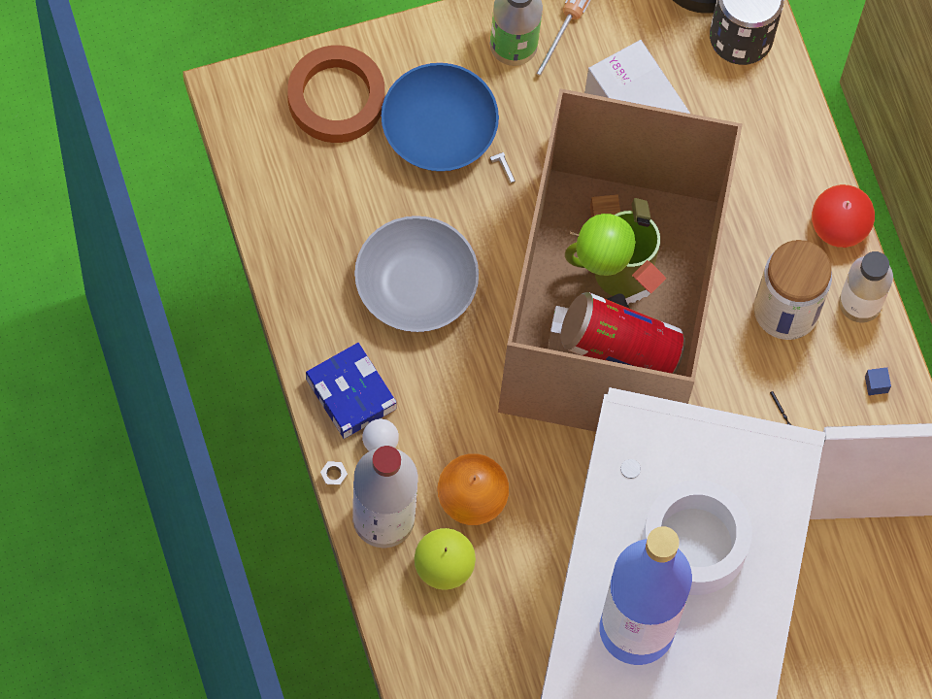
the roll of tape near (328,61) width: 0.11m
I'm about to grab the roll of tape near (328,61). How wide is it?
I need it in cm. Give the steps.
Actual size ≈ 11.0 cm (from the question)
So the width is 11.0 cm.
